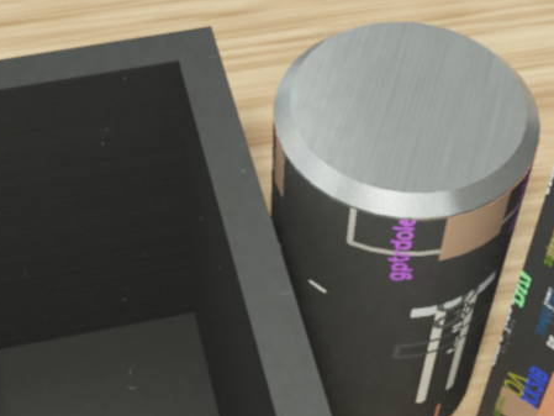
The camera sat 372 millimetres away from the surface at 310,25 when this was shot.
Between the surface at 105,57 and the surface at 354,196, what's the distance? 59 millimetres
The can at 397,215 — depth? 210 millimetres
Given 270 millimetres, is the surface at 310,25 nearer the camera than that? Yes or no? no
